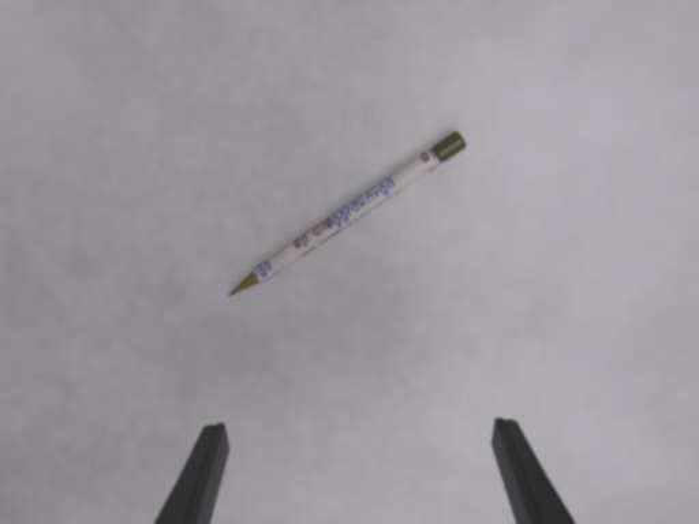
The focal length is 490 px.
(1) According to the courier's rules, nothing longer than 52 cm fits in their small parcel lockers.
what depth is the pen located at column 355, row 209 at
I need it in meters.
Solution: 0.19 meters
